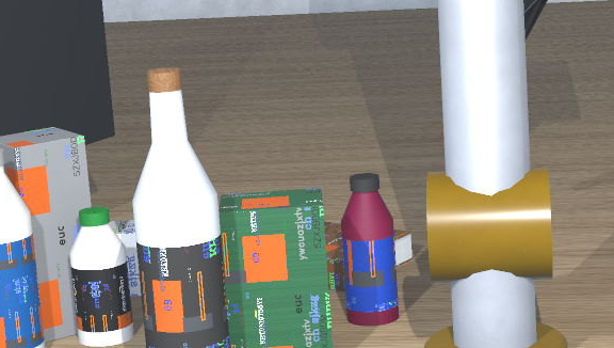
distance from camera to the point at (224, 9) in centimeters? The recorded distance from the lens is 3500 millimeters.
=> 350 cm
